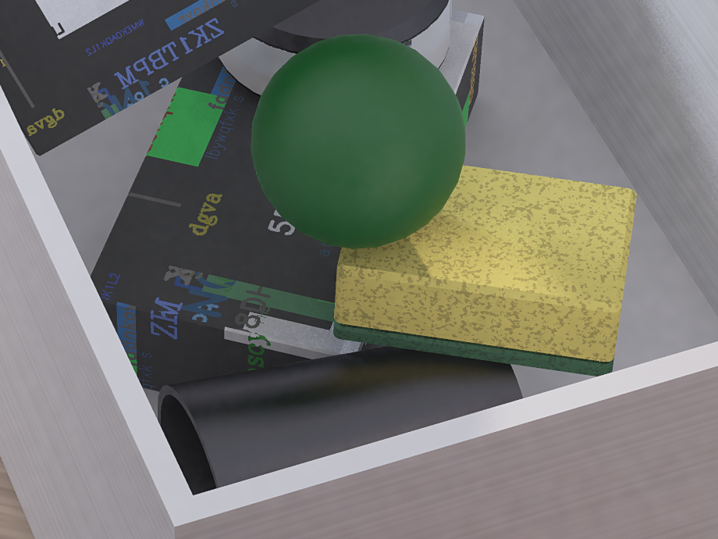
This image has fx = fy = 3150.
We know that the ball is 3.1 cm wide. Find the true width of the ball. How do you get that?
True span = 3.1 cm, as given
There's nothing to calculate: the width is 3.1 cm.
